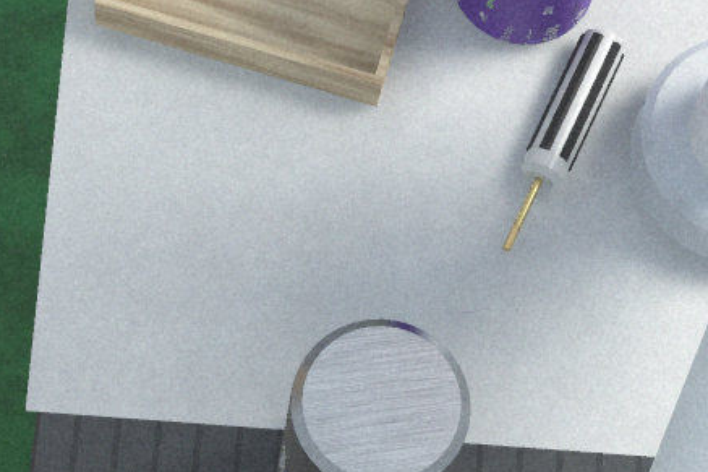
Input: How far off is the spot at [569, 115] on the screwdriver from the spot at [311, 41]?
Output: 117 mm.
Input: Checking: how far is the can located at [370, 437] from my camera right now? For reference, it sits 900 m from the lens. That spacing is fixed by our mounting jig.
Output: Roughly 905 mm. The 900 m figure must have the wrong number or unit.
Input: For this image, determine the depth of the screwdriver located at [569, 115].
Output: 1064 mm.
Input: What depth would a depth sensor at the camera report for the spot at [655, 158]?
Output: 1045 mm.
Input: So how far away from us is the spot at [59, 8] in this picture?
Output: 2036 mm.
